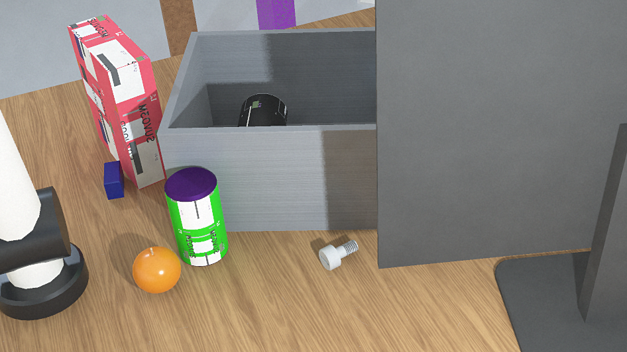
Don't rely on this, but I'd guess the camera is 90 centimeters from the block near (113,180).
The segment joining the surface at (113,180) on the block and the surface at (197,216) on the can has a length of 22.1 centimeters.
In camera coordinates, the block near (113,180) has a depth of 112.6 centimeters.
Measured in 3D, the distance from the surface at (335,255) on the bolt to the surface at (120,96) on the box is 36.3 centimeters.
